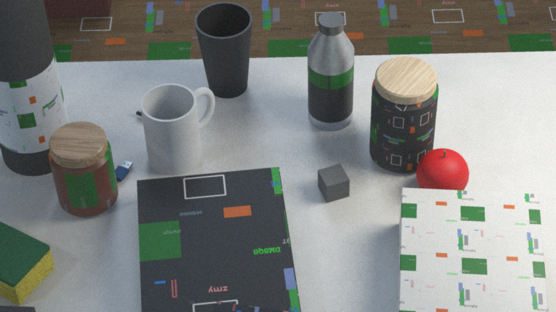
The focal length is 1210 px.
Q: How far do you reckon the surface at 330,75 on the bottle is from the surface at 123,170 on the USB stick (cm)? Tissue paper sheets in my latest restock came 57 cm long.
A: 28
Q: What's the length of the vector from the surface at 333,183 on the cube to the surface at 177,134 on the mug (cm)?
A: 19
